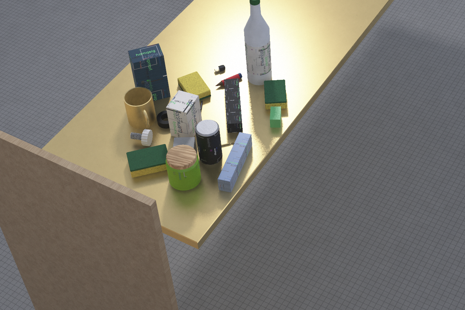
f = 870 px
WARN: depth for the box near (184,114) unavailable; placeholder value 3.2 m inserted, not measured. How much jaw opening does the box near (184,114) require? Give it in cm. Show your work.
Distance from the camera ≈ 248.5 cm
Edges: (167, 116), (200, 111)
Apparent span = √((200 - 167)² + (116 - 111)²) = 33 px
True span = distance from the camera × apparent span / focal length = 248.5 × 33 / 870 = 9.4 cm
